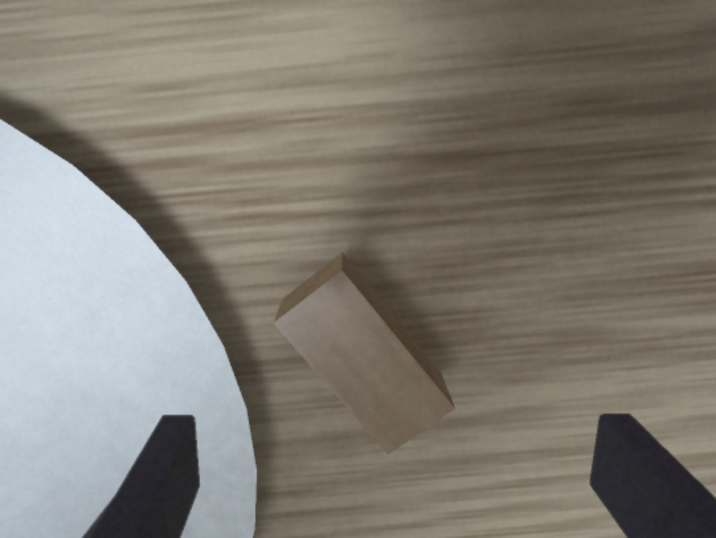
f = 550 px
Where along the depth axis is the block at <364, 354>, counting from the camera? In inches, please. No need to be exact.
6 inches
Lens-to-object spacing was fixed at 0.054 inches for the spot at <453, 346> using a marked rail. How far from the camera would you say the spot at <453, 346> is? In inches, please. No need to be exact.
That 0.054 inches doesn't fit this picture. I'd estimate 7 inches.
